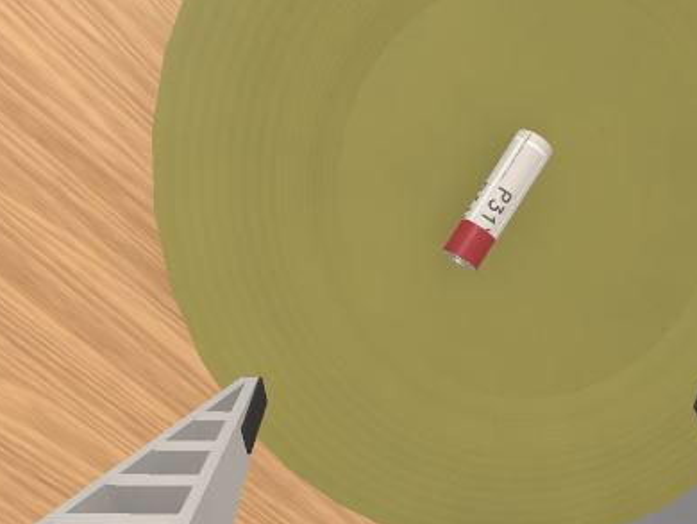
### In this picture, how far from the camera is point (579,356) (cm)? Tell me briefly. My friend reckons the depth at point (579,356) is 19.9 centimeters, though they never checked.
About 22.5 cm.

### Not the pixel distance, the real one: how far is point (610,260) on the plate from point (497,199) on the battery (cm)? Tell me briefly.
Estimated: 5.8 cm.

